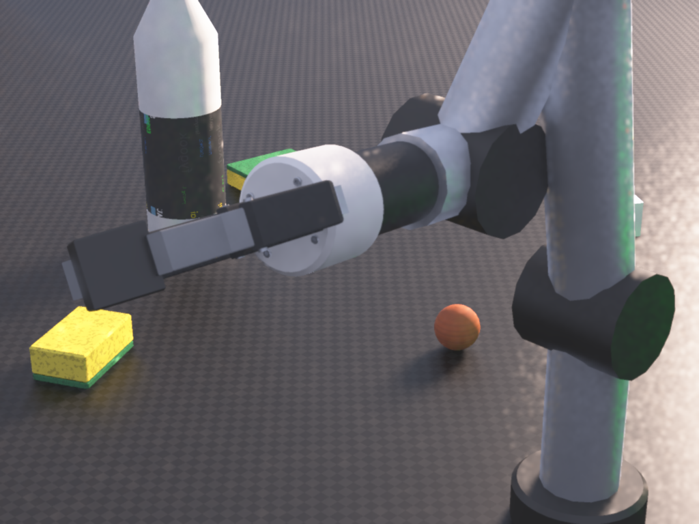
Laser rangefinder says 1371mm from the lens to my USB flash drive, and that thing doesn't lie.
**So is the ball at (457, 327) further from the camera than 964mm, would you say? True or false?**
true

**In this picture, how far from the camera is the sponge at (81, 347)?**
Maybe 1135mm.

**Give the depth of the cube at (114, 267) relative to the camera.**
559mm.

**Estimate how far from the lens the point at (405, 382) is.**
Somewhere near 1143mm.

